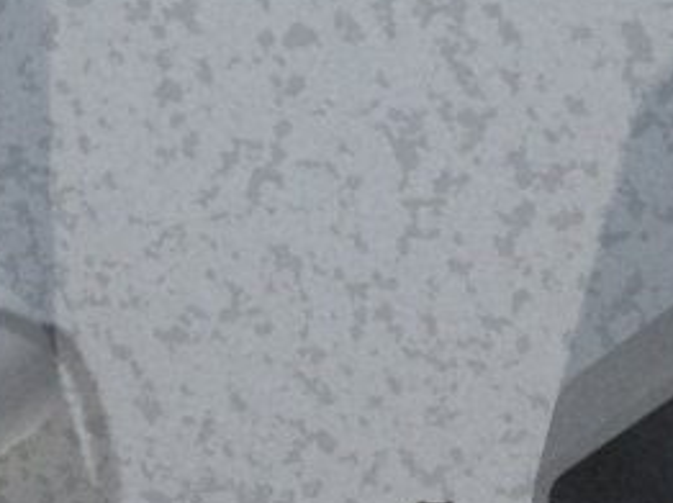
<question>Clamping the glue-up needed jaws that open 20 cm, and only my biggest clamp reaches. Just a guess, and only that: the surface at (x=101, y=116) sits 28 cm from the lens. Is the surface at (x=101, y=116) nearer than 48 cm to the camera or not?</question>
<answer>Yes.</answer>
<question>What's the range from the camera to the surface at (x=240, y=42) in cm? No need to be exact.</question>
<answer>~31 cm.</answer>
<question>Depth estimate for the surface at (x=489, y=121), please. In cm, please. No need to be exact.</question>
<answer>~28 cm.</answer>
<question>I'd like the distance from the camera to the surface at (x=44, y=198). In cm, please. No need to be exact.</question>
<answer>~35 cm.</answer>
